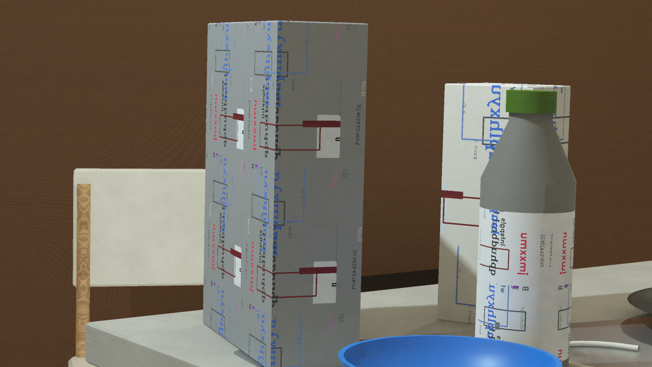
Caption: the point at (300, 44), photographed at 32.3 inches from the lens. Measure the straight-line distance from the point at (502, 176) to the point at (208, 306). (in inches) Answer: 10.2 inches
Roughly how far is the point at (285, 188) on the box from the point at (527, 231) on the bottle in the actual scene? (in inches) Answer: 5.7 inches
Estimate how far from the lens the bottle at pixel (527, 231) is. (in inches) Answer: 31.5 inches
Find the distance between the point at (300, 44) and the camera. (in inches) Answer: 32.3 inches
